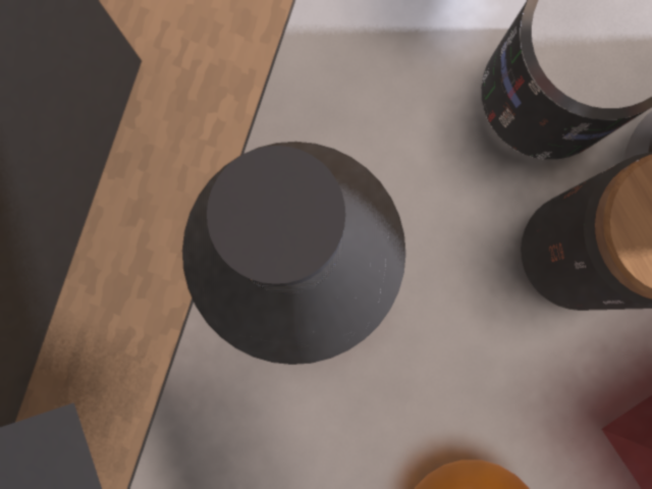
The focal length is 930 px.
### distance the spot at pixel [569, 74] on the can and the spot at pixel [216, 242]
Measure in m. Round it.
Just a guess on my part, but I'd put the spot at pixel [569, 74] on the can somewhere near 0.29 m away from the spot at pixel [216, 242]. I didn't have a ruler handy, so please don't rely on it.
0.25 m

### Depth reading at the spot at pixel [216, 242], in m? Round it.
0.2 m

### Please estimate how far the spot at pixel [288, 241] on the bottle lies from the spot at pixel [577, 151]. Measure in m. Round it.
0.32 m

